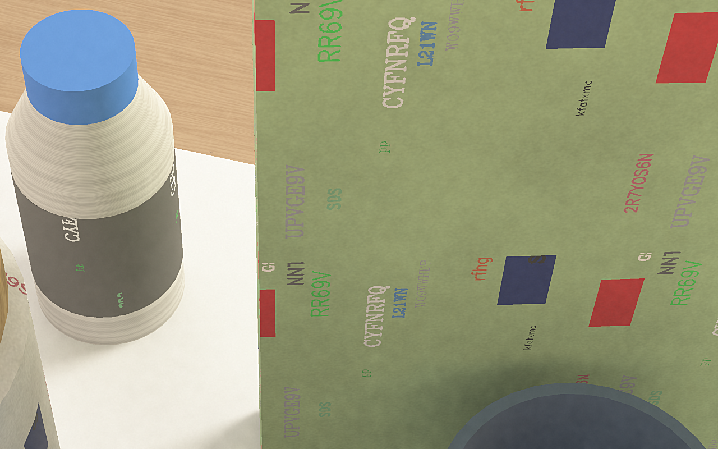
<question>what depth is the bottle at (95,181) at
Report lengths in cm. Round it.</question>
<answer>42 cm, roughly.</answer>
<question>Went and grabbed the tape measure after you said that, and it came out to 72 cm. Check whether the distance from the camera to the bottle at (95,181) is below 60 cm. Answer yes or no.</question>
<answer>No</answer>
